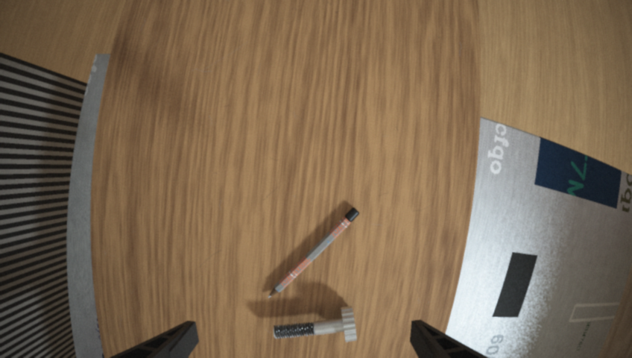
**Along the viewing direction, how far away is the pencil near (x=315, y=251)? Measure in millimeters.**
About 229 mm

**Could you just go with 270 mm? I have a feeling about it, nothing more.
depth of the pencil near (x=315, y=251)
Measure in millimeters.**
About 229 mm

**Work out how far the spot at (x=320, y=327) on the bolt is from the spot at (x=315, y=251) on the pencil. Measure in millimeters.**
About 60 mm

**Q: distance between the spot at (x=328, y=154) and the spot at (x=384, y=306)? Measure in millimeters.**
About 133 mm

